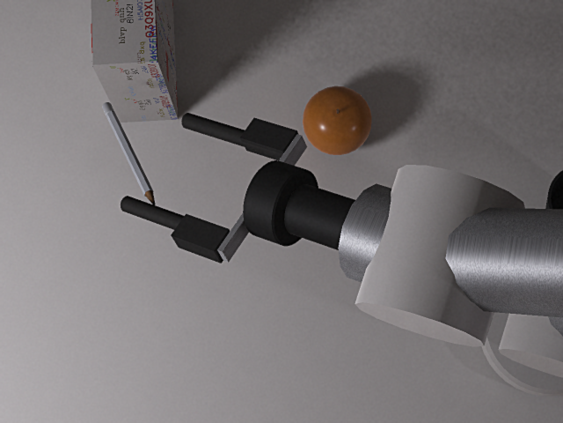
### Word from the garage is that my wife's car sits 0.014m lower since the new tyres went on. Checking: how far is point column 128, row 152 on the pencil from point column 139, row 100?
0.16m

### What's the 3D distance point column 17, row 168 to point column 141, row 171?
0.28m

